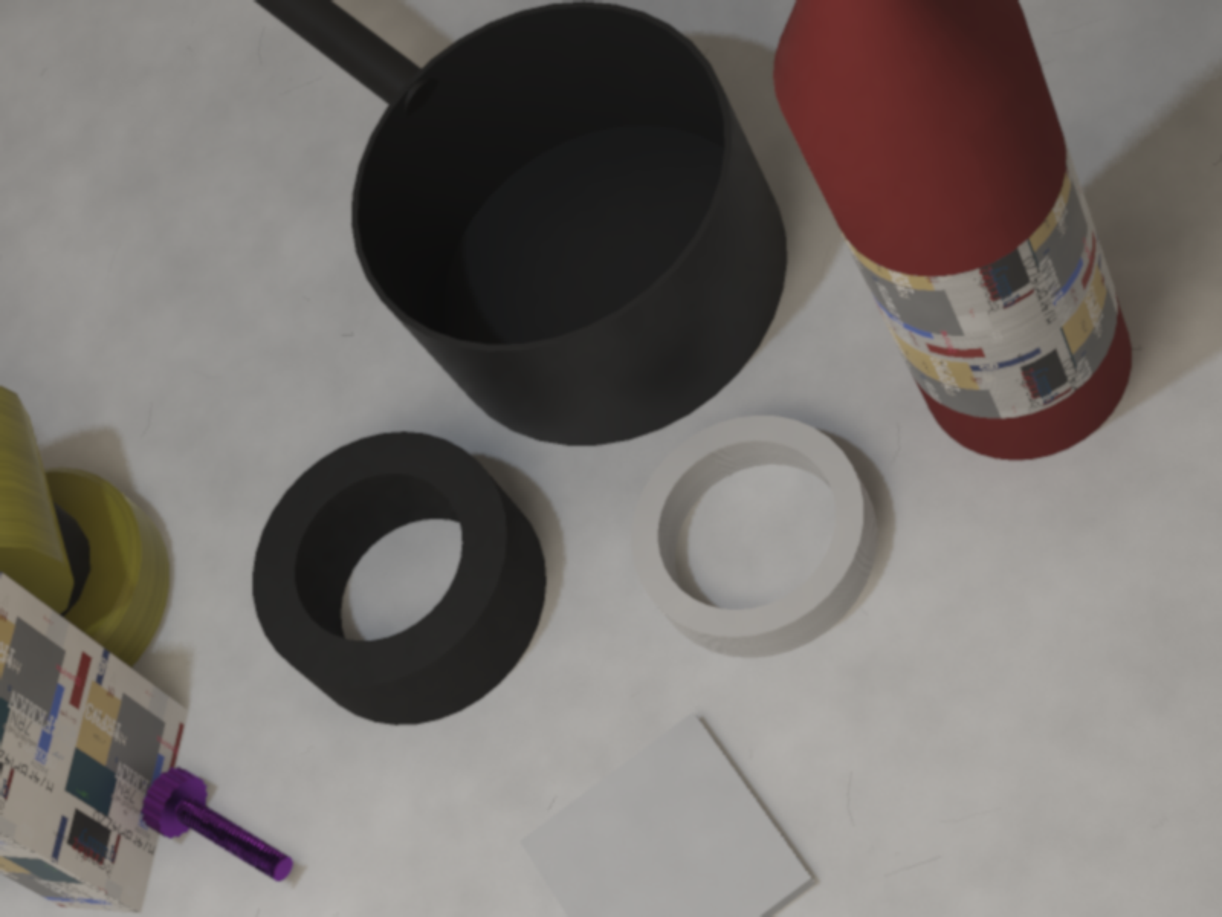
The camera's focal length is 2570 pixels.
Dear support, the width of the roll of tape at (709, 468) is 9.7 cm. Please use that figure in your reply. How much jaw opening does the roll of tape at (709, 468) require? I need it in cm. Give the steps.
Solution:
Physical size = 9.7 cm (given)
Answer: 9.7 cm
